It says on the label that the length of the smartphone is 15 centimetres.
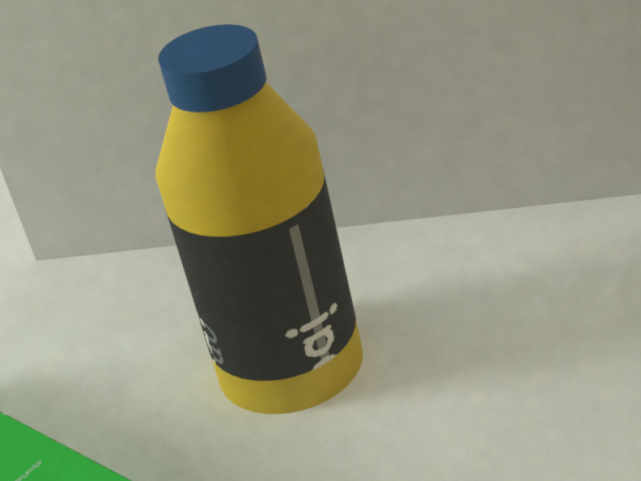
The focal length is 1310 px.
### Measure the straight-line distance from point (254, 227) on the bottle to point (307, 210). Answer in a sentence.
The vector from point (254, 227) on the bottle to point (307, 210) has a length of 1.8 centimetres.

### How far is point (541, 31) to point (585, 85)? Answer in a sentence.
Going straight from point (541, 31) to point (585, 85) covers 2.8 centimetres.

